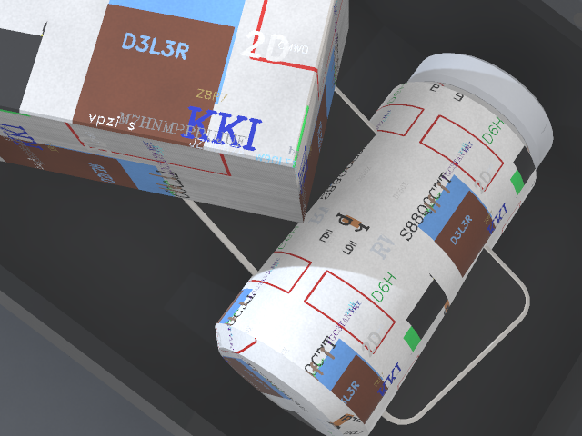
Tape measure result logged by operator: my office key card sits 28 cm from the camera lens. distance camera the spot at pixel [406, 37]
40 cm.
